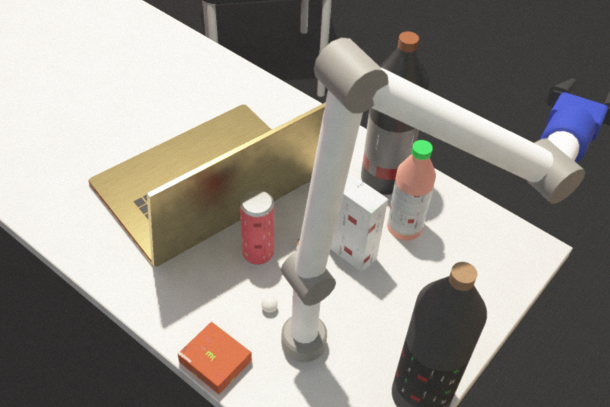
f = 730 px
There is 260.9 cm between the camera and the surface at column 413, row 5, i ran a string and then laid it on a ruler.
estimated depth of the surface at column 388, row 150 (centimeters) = 104.1
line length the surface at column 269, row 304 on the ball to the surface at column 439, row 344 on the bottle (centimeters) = 28.1
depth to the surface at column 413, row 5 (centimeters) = 260.9
